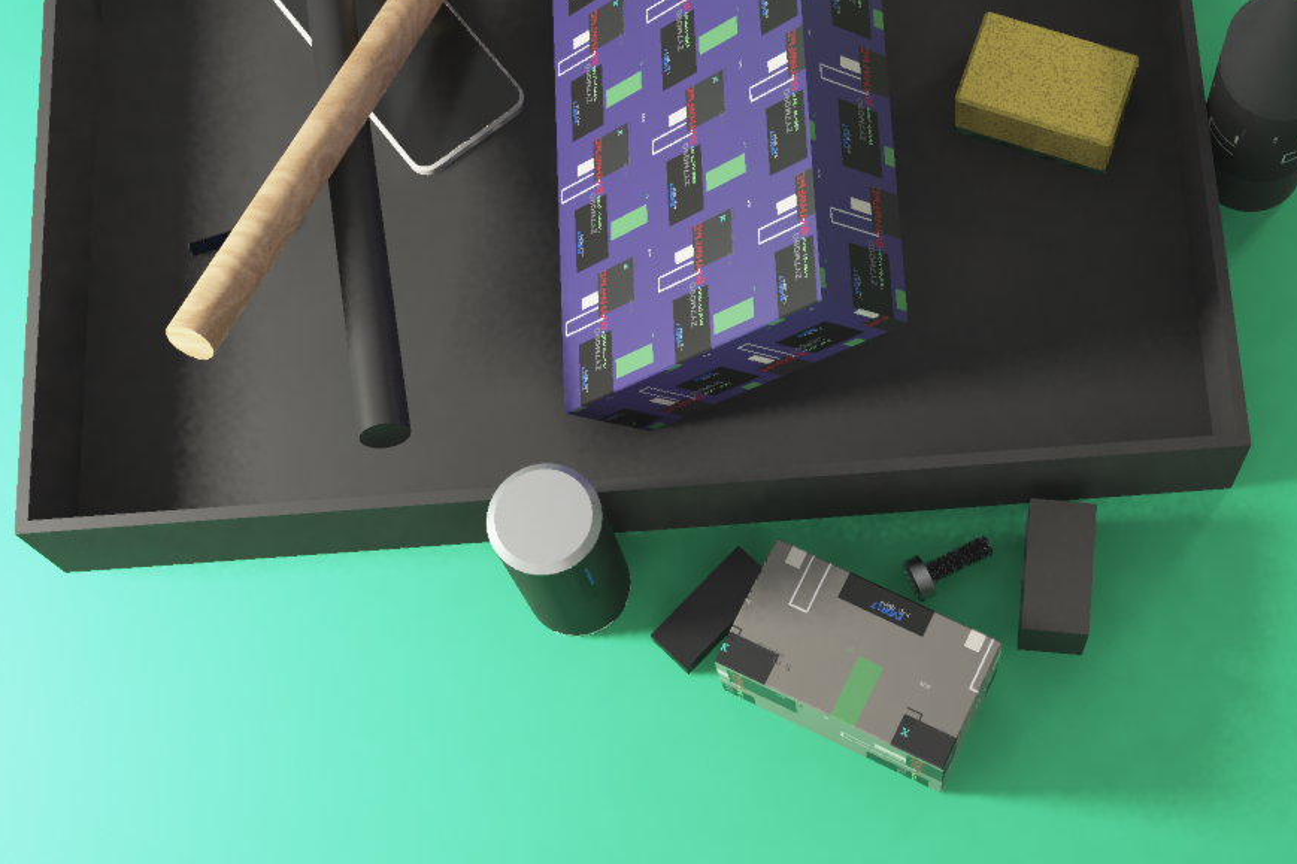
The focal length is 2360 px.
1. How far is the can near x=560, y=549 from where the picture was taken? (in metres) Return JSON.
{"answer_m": 1.074}
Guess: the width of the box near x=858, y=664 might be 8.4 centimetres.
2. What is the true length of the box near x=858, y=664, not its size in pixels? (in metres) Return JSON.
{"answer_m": 0.122}
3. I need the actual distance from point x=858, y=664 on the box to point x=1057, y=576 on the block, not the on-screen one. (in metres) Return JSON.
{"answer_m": 0.11}
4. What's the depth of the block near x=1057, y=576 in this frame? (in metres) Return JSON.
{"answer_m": 1.158}
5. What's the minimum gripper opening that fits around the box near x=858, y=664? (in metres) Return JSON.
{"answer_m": 0.078}
